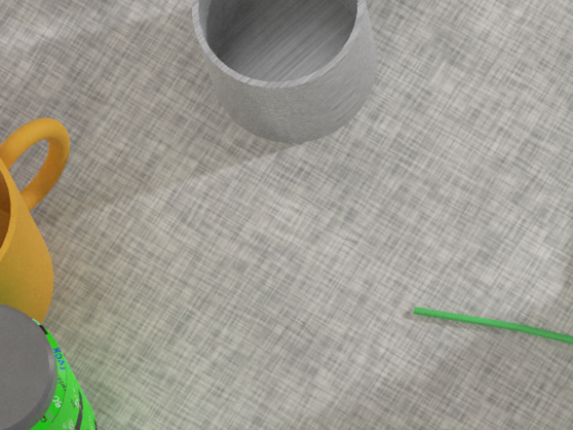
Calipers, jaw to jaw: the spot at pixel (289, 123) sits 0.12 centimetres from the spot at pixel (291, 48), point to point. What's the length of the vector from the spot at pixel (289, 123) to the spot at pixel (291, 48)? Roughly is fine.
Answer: About 5 centimetres, going by the photo. Is 0.12 centimetres a typo?
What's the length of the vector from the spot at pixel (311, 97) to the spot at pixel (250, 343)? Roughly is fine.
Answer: 12 centimetres
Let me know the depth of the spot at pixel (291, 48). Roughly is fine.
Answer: 203 centimetres
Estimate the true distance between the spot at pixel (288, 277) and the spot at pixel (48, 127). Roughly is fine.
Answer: 14 centimetres
